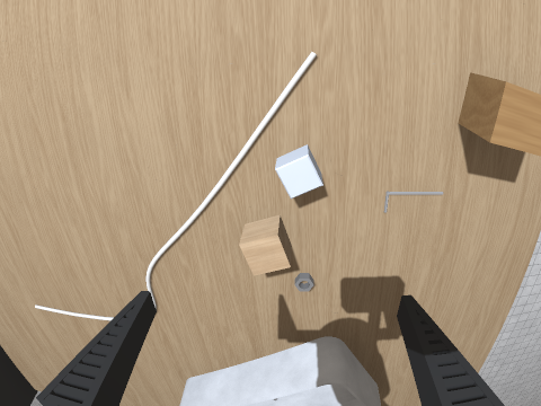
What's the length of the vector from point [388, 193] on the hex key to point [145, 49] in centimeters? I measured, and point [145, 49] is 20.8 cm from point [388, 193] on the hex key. 20.8 cm.
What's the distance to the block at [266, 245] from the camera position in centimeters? Around 24.1 cm.
